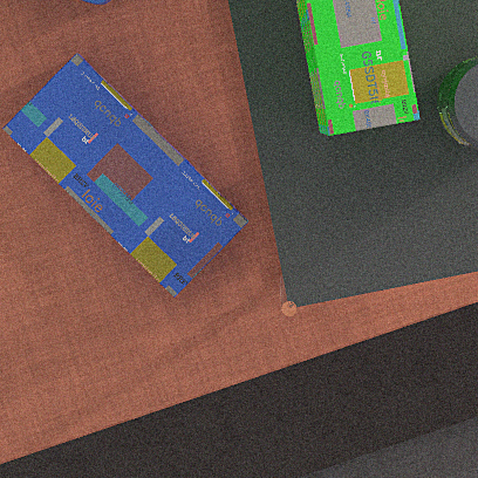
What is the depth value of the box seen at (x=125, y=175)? 228 cm.
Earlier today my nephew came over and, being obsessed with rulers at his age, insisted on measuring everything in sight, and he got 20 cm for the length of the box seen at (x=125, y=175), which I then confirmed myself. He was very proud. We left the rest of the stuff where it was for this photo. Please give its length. 20 cm.
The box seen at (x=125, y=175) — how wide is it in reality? 9 cm.
